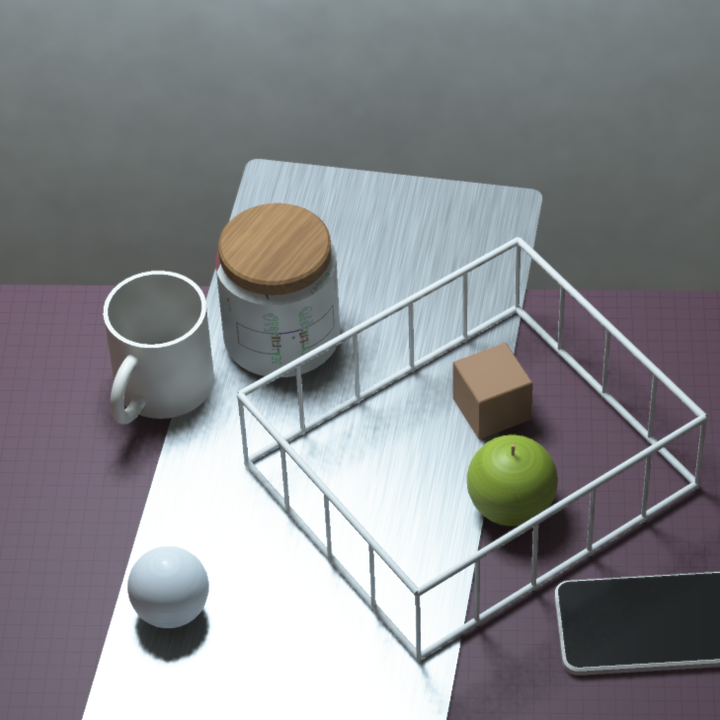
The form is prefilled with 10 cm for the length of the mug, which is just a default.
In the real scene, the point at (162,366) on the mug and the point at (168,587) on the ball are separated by 19 cm, point to point.
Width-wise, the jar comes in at 9 cm.
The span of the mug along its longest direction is 11 cm.
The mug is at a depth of 183 cm.
